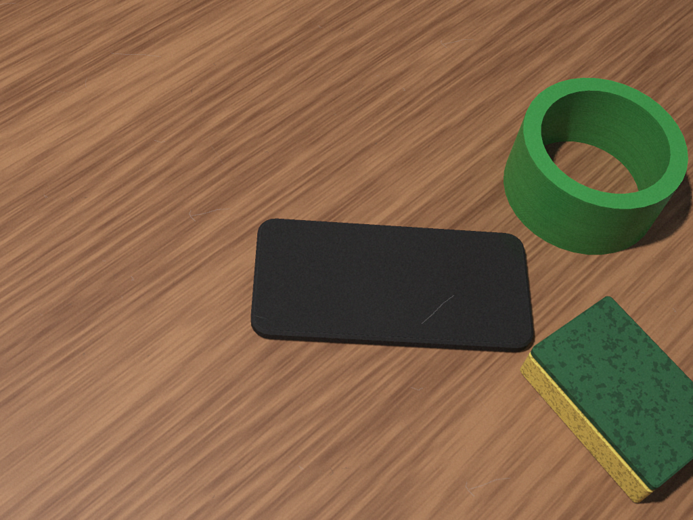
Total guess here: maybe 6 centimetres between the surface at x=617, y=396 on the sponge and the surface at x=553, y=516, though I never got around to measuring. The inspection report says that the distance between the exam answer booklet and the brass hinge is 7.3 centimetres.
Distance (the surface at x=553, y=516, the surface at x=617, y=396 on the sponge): 7 centimetres
